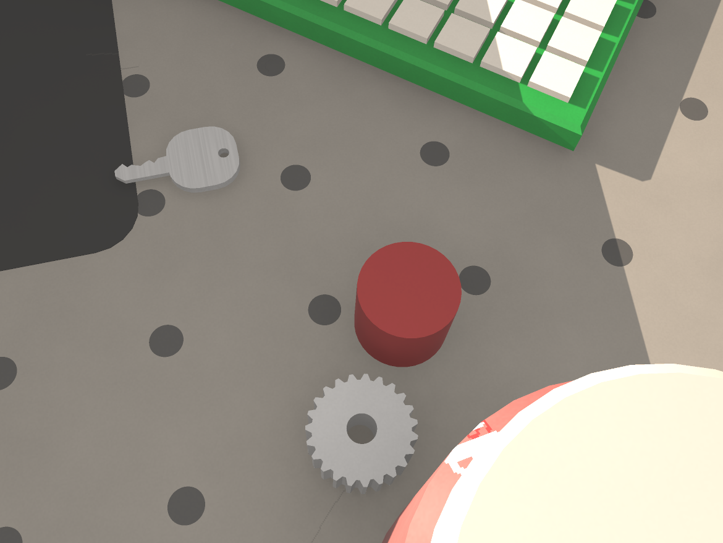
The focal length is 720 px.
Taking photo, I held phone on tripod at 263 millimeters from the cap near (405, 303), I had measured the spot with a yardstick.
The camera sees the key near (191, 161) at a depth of 321 millimeters.
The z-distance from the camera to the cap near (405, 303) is 263 millimeters.
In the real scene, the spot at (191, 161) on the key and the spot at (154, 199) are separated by 24 millimeters, point to point.
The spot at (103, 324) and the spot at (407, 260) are 127 millimeters apart.
